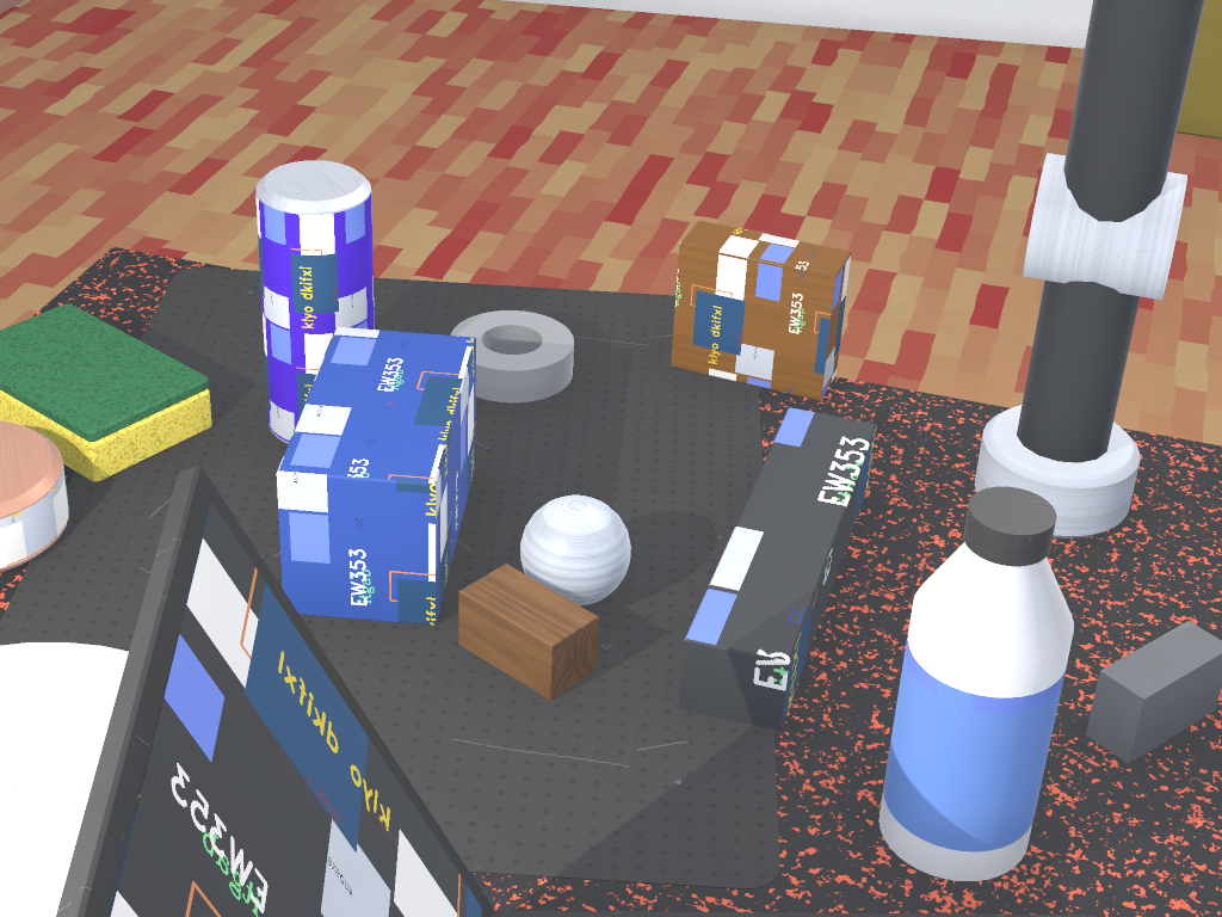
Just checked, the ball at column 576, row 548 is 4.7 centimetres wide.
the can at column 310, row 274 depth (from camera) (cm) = 90.1
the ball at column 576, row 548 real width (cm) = 4.7
